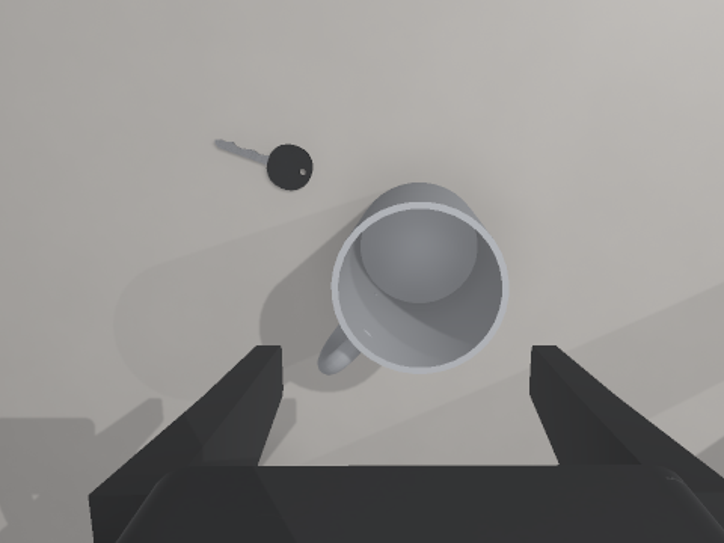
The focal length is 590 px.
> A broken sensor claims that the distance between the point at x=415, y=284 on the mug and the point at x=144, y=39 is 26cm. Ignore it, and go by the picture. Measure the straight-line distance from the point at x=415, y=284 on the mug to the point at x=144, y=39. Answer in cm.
21.6 centimeters
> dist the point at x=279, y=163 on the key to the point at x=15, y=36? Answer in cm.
16.9 centimeters
